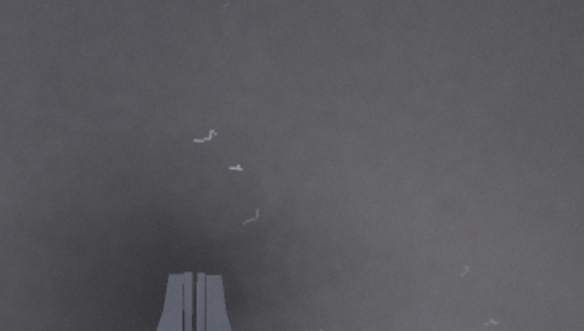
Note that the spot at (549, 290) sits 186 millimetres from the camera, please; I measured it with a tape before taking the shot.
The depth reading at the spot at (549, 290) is 186 millimetres.
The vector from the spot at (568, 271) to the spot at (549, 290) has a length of 6 millimetres.
